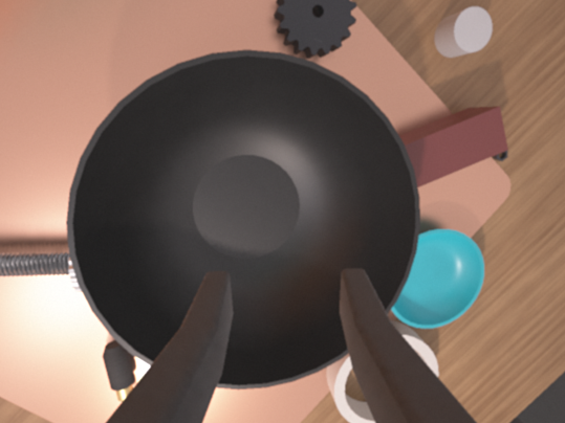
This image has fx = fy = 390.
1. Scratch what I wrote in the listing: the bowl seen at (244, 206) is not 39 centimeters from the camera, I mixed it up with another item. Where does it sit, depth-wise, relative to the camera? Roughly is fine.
29 centimeters
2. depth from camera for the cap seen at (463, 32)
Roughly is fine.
27 centimeters
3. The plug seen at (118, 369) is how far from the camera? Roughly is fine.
29 centimeters
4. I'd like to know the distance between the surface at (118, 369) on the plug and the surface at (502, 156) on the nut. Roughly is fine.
35 centimeters
